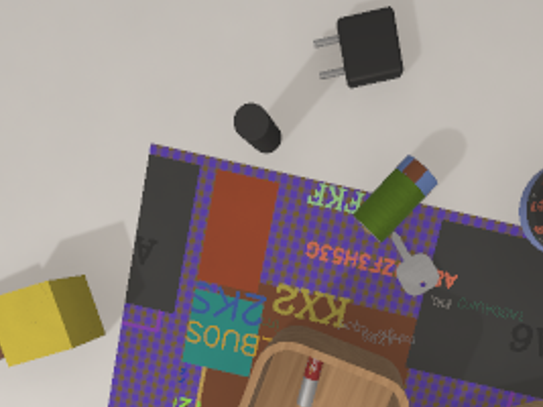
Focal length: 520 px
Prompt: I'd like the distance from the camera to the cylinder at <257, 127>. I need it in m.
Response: 0.306 m.

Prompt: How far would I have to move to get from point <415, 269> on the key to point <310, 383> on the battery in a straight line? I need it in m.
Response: 0.102 m.

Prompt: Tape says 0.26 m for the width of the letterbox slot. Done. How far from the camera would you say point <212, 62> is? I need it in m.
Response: 0.365 m.

